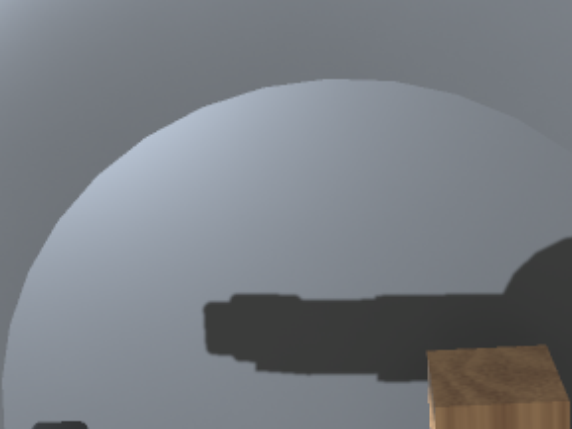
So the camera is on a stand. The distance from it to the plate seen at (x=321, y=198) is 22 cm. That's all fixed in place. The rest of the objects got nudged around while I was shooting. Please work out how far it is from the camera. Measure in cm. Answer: 22 centimetres
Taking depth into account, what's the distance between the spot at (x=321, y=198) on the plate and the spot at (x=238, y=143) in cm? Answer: 2.1 centimetres
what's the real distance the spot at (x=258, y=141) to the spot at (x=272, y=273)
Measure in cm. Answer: 2.9 centimetres
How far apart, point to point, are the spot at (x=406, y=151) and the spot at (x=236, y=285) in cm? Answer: 4.7 centimetres
